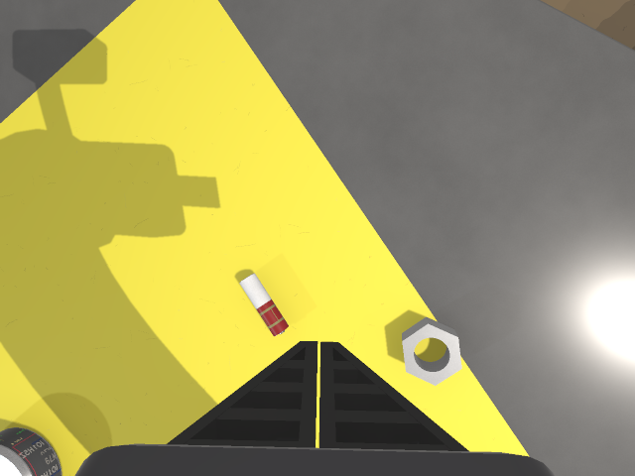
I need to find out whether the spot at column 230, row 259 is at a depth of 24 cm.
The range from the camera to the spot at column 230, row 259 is 34 cm.
